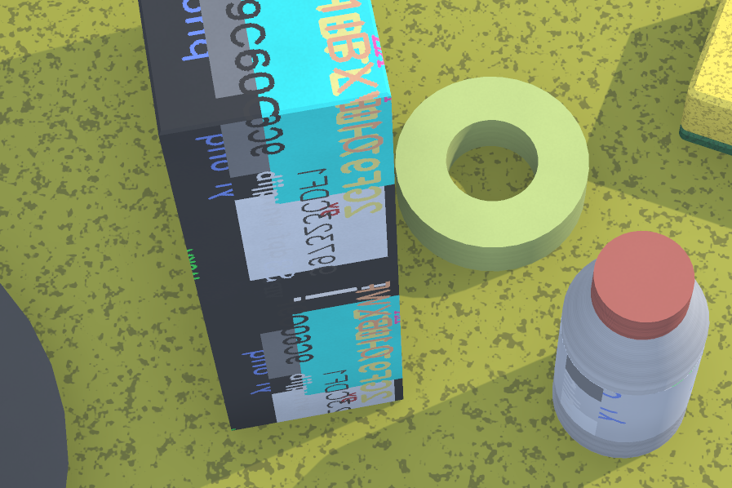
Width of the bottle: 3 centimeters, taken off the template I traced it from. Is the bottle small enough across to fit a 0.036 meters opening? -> yep
